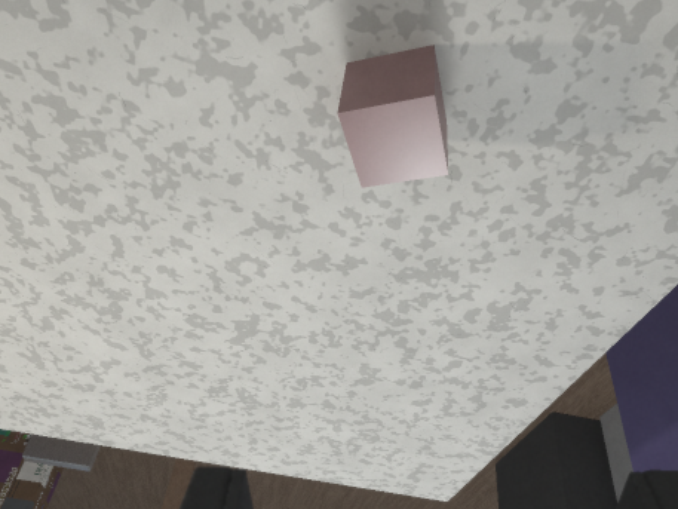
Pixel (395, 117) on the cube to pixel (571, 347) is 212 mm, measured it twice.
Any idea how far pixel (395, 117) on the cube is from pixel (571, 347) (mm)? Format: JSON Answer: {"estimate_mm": 212}
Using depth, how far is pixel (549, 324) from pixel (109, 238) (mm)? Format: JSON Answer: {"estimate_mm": 248}
